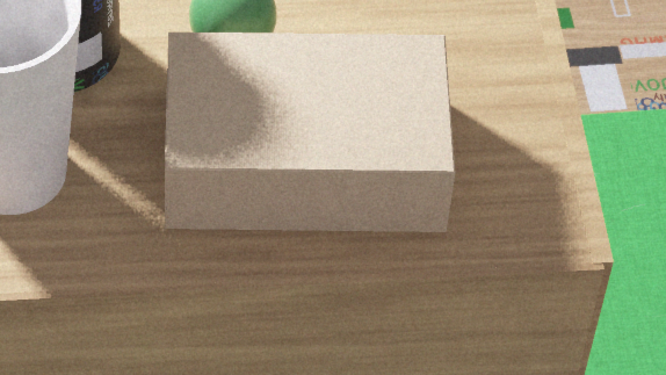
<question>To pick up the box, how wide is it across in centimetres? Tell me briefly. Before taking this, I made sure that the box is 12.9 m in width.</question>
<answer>It looks closer to 12.9 centimetres, so I'd double-check that 12.9 m.</answer>
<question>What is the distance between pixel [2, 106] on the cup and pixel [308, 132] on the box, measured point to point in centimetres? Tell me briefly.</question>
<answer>They're about 14.2 centimetres apart.</answer>
